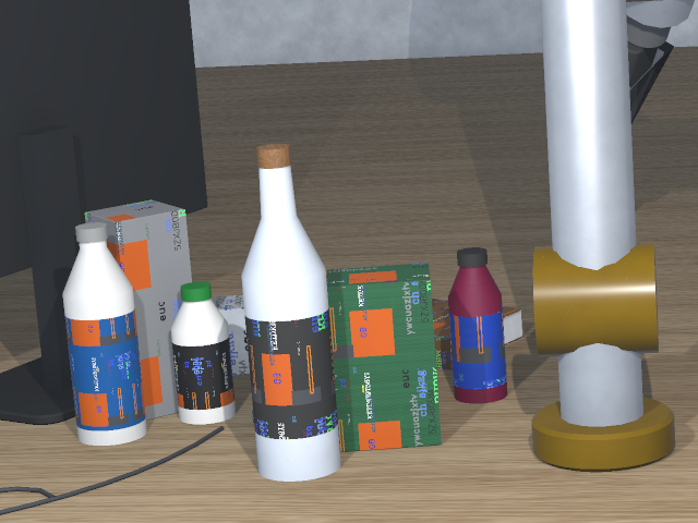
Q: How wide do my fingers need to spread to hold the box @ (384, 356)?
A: 0.09 m
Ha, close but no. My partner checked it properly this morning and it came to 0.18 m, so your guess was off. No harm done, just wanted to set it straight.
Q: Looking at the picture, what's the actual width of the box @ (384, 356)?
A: 0.18 m
